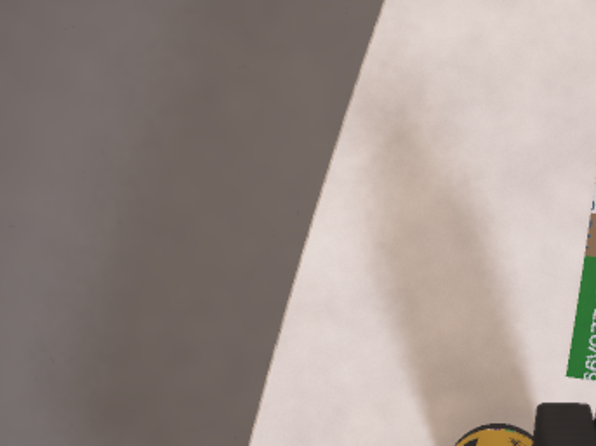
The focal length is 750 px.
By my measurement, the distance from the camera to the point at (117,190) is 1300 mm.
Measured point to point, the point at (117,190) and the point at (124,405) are 370 mm apart.
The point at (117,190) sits 1300 mm from the camera.
